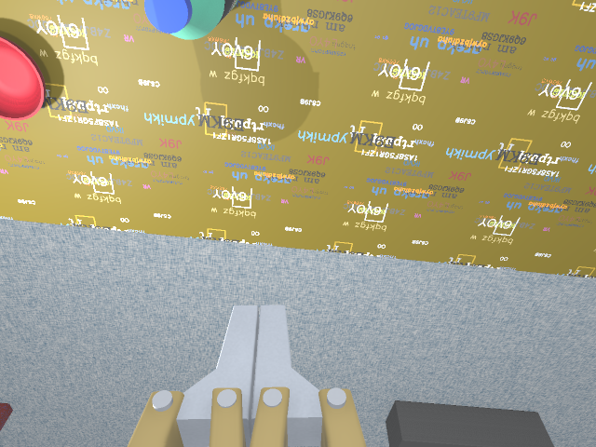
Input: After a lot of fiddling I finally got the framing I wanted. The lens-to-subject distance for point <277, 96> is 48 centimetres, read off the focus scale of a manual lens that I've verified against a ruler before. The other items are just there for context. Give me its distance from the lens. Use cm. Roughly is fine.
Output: That's 48 centimetres.
